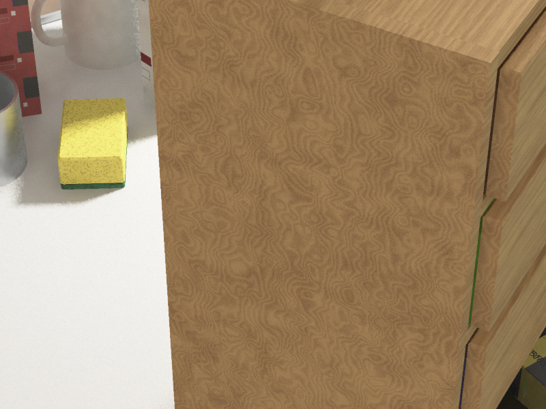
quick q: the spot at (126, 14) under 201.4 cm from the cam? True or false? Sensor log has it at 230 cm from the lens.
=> false
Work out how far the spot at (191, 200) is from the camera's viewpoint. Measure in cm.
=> about 136 cm
